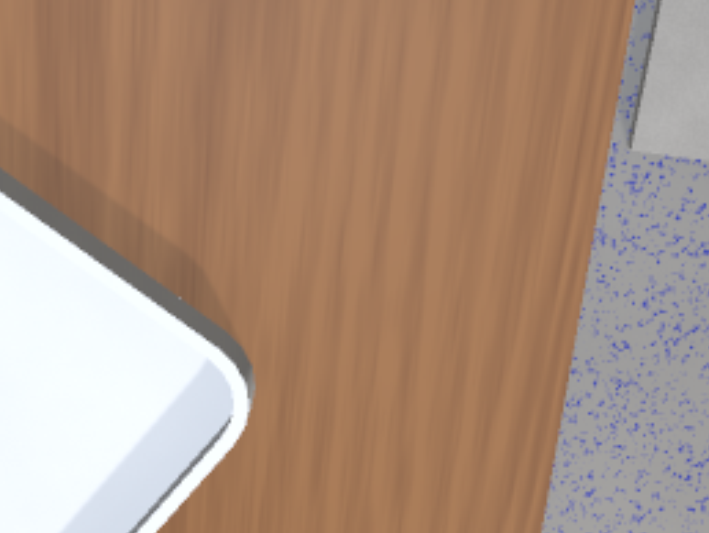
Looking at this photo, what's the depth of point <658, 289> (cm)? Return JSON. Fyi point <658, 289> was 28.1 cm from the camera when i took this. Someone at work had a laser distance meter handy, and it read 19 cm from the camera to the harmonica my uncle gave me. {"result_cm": 28.1}
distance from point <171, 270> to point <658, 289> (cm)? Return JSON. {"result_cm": 13.4}
